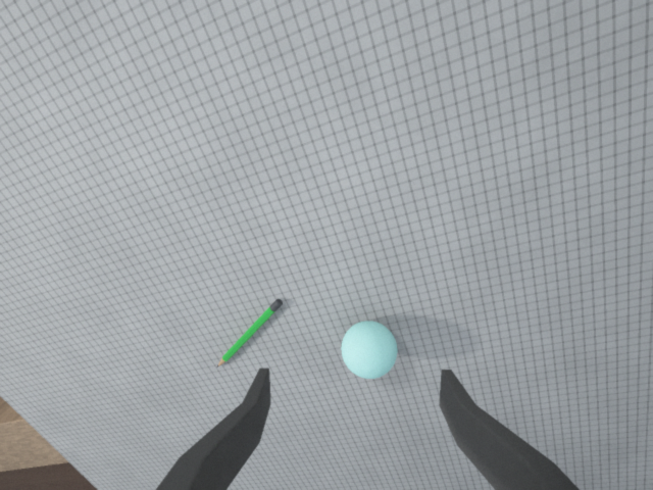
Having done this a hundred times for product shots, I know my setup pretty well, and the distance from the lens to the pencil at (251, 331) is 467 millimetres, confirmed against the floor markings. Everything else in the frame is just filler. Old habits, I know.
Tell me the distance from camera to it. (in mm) 467 millimetres
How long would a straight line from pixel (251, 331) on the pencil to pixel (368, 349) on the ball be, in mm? ~169 millimetres
